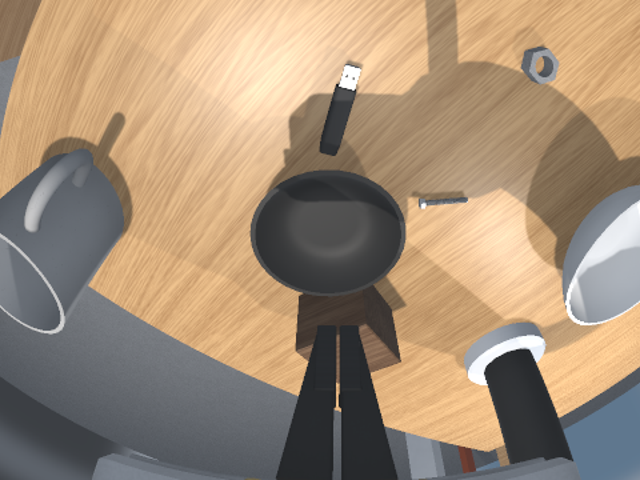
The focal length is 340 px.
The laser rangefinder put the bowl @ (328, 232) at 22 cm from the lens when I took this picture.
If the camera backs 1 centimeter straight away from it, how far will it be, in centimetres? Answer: It works out to 23 centimeters.
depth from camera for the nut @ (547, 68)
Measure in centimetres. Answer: The camera is 14.7 centimeters from the nut @ (547, 68).
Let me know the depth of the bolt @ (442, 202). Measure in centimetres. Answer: Depth: 20.3 centimeters.
